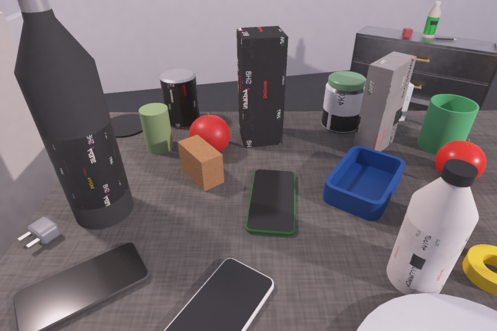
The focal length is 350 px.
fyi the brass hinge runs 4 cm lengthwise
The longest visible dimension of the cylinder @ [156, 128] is 10 cm.
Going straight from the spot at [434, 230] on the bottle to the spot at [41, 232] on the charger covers 49 cm.
